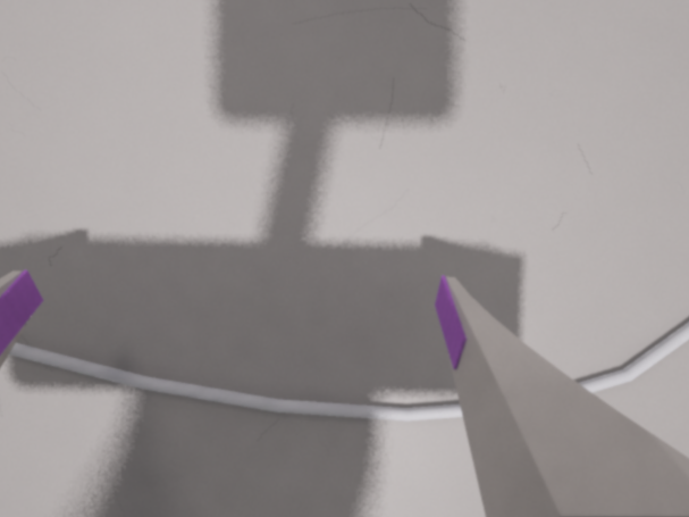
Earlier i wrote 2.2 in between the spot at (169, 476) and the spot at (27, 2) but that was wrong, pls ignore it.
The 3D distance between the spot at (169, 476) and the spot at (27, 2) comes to 5.7 in.
